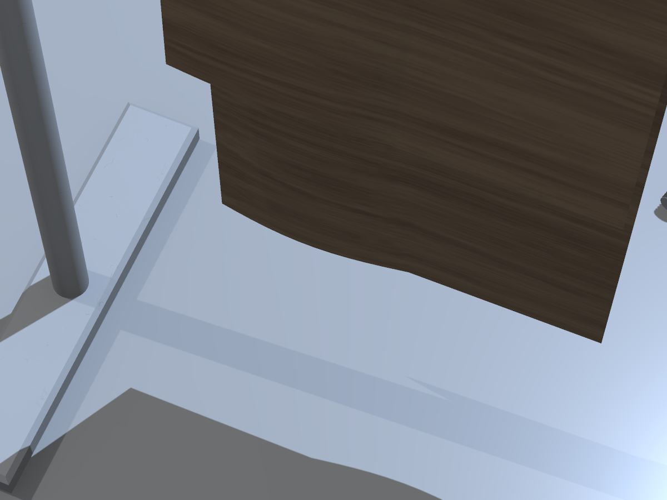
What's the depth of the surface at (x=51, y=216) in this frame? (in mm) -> 723 mm
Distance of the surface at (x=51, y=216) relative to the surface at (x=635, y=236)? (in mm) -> 227 mm
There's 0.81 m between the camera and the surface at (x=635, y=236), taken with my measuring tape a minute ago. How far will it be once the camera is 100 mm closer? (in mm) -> 710 mm
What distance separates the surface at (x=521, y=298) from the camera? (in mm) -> 684 mm
